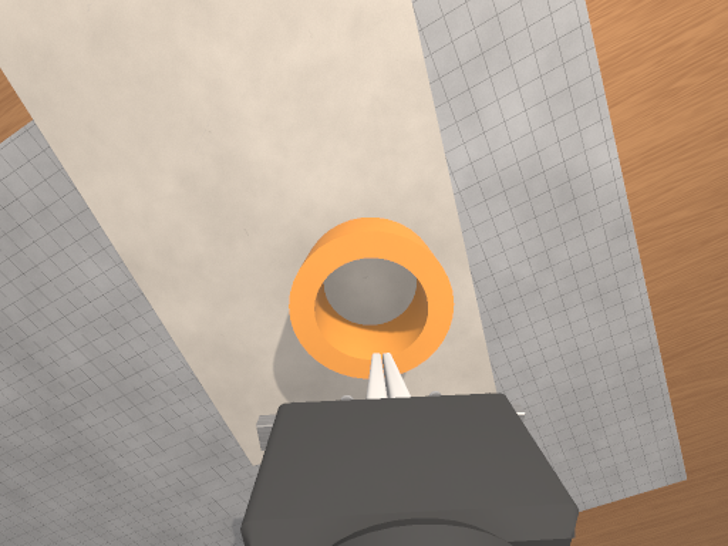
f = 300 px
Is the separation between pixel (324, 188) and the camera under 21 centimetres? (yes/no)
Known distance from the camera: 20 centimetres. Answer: yes
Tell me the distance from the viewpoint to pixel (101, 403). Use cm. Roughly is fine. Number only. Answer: 26
